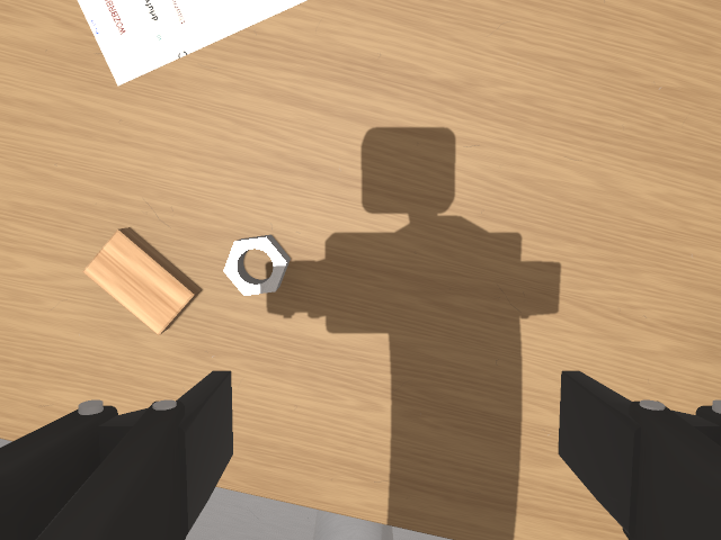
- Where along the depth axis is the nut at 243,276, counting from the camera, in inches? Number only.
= 11.9
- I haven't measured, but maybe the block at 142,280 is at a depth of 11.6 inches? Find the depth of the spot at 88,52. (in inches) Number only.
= 11.6
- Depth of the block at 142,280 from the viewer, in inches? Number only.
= 11.7
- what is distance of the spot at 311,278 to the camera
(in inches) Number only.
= 12.4
